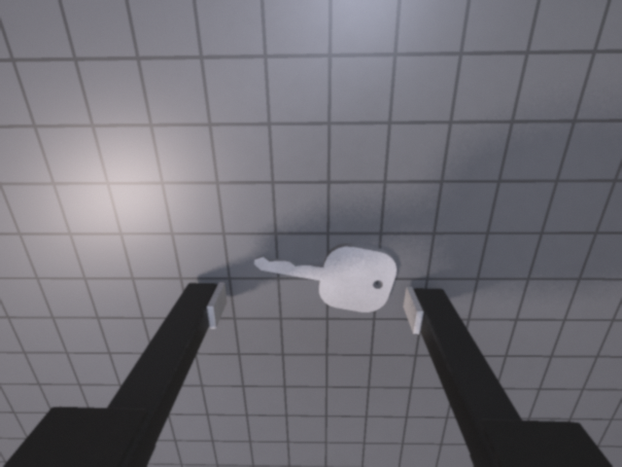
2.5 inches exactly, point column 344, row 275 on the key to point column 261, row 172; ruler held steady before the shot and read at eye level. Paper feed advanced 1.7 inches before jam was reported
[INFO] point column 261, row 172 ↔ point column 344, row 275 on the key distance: 2.5 inches.
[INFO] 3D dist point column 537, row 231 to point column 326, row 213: 3.9 inches.
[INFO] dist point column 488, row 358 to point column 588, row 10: 6.6 inches.
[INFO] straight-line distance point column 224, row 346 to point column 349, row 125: 5.4 inches.
